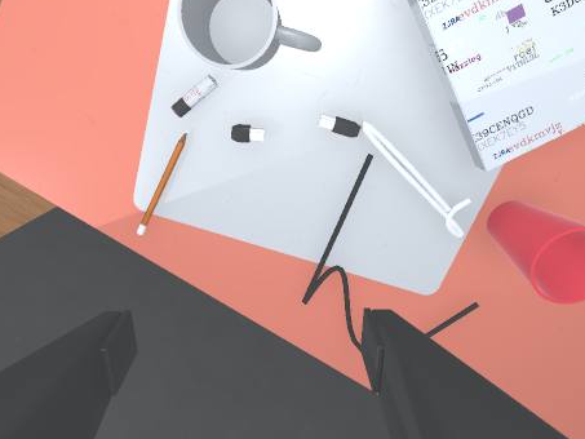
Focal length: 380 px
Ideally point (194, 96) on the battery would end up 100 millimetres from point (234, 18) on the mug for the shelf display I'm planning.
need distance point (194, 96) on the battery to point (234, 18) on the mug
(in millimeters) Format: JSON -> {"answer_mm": 81}
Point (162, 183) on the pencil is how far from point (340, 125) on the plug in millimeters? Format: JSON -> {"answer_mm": 198}
